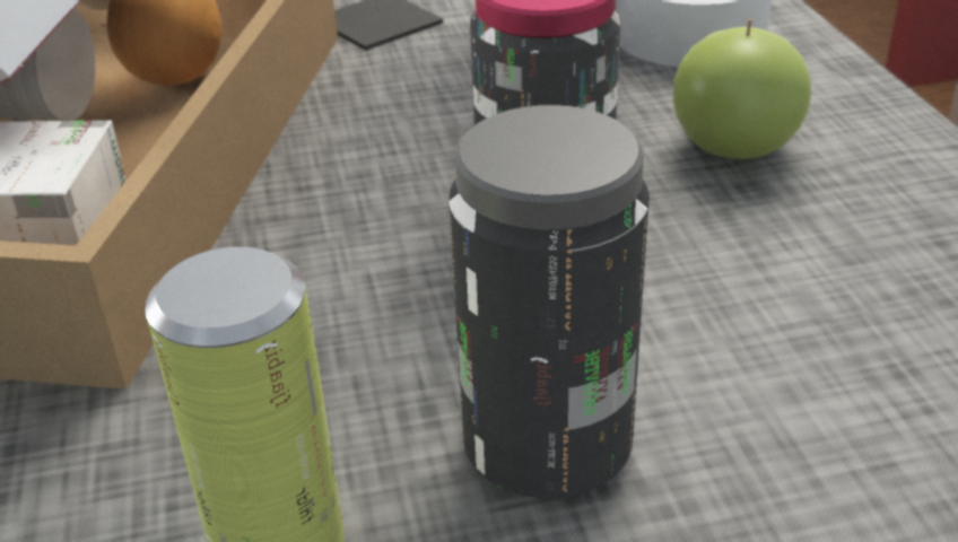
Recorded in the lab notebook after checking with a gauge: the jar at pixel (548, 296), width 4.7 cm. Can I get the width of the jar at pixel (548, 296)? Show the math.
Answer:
Physical size = 4.7 cm, as given
Answer: 4.7 cm
